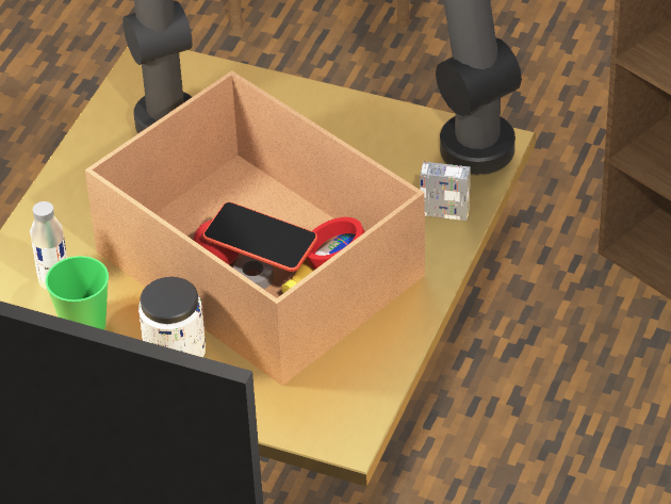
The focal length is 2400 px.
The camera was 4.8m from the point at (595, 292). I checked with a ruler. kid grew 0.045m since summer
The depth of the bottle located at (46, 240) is 3.5m.
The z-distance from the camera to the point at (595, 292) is 4.8m.
